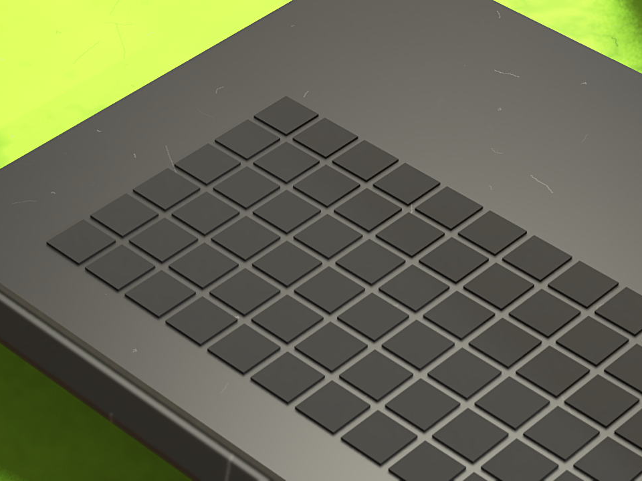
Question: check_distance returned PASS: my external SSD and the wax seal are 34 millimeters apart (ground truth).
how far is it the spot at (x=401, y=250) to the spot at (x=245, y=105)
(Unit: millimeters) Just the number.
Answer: 97

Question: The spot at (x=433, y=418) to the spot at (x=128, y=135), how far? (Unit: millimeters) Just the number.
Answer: 175

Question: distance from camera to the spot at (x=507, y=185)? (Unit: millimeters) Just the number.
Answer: 762

